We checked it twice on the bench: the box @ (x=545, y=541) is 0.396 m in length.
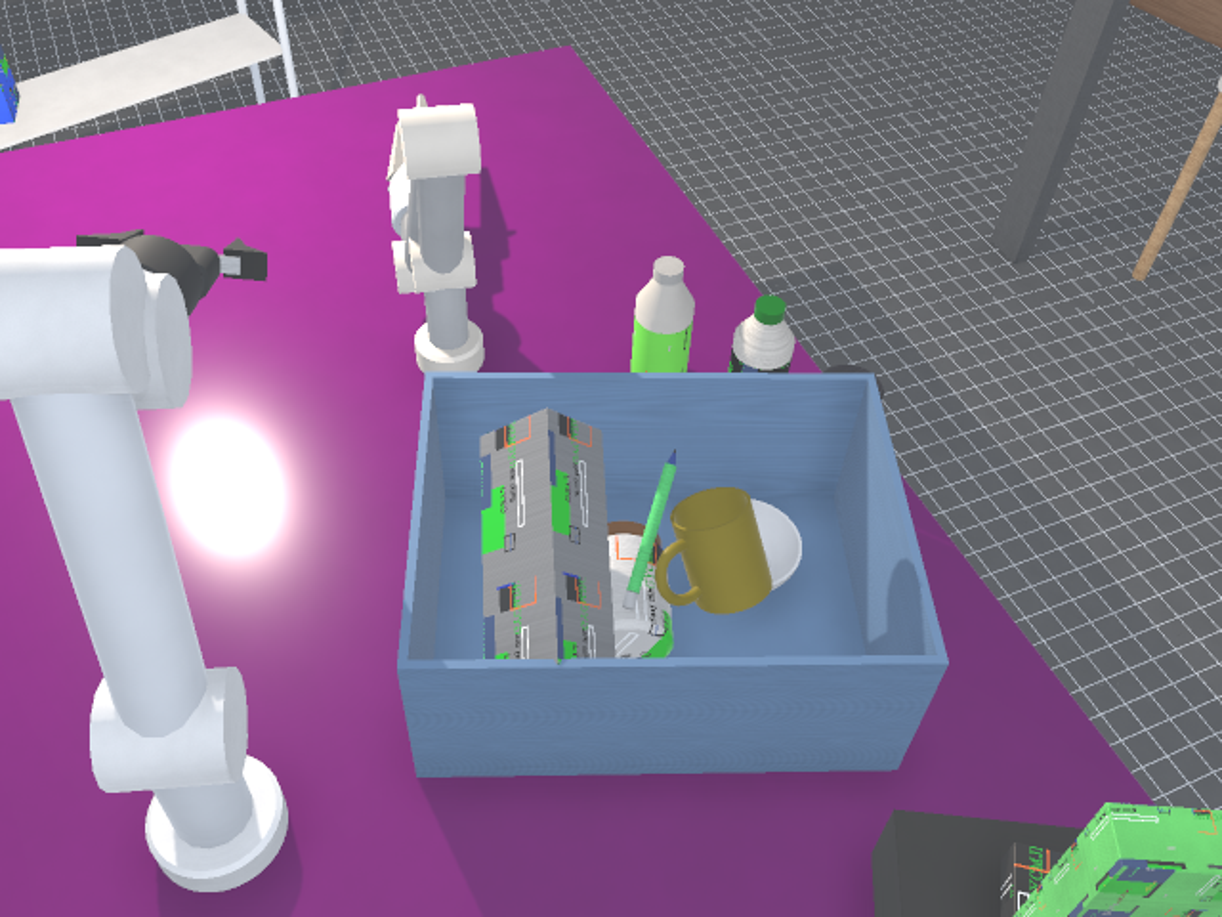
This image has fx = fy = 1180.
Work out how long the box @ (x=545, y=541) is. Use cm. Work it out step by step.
Physical span ~ 39.6 cm (your figure)
There's nothing to calculate: the length is 39.6 cm.
